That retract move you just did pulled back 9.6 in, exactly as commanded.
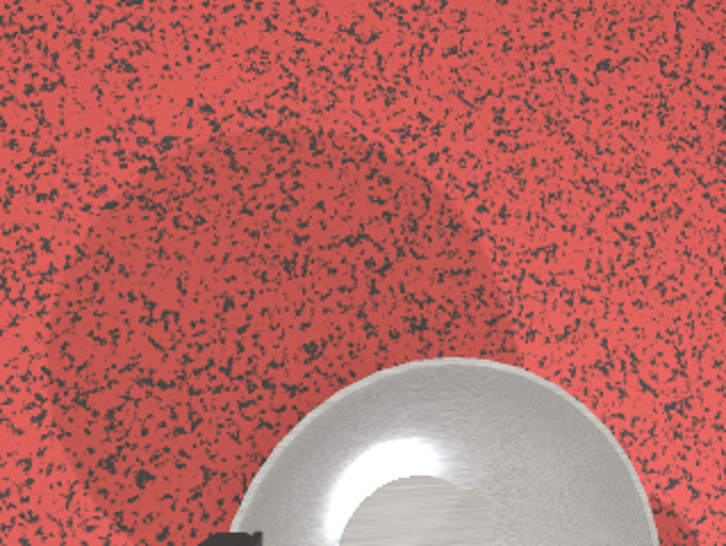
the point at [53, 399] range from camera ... 18.1 in
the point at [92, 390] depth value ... 18.3 in
